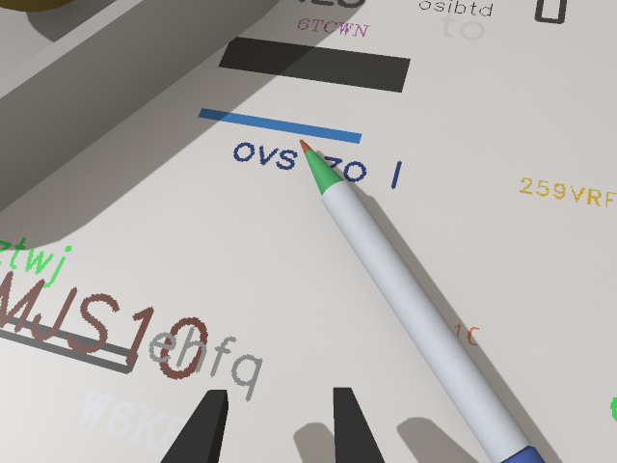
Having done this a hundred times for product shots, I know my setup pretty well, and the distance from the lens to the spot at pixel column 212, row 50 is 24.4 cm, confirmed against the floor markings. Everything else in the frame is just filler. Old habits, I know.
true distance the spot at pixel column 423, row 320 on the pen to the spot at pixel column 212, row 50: 15.1 cm.
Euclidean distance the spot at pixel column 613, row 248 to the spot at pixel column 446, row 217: 5.4 cm.
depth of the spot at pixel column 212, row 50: 24.4 cm.
